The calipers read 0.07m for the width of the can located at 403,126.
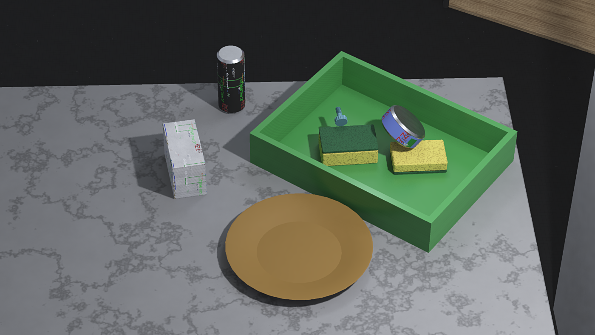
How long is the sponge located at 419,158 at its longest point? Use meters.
Around 0.09m
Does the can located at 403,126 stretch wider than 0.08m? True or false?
False
